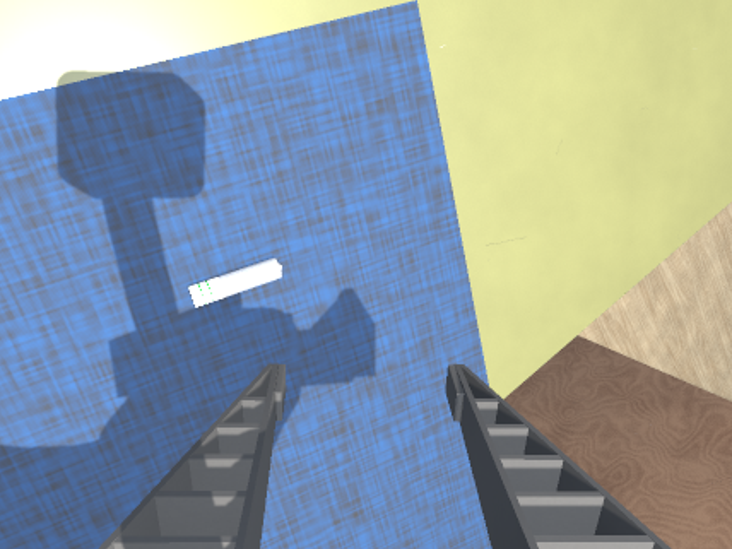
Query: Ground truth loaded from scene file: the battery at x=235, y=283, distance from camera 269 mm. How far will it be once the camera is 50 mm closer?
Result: 219 mm
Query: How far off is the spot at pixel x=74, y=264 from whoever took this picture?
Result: roughly 251 mm
